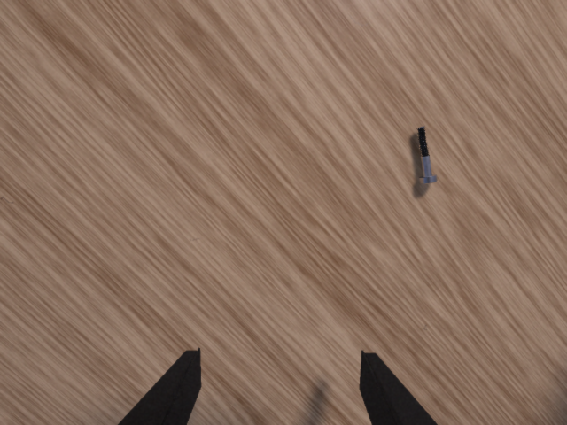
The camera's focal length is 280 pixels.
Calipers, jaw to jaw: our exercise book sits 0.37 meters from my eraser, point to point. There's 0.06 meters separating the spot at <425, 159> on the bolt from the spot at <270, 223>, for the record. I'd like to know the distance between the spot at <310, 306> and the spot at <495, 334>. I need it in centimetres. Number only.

7.7

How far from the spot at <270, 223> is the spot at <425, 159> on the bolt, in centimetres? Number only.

6

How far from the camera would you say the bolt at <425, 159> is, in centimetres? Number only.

9.9

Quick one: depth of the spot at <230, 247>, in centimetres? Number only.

10.7

